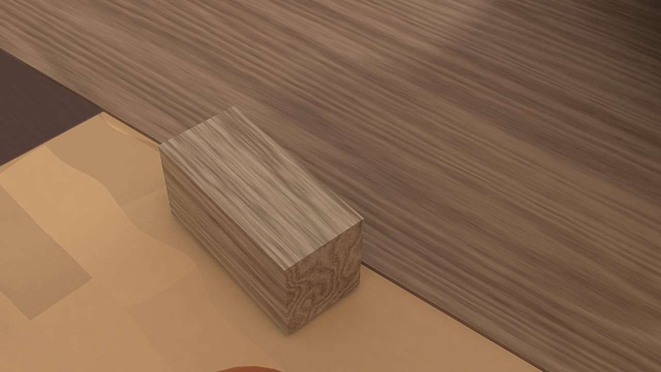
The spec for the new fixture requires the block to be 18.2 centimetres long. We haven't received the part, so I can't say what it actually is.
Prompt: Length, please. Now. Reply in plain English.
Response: 8.2 centimetres.

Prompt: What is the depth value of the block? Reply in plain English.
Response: About 27 centimetres.

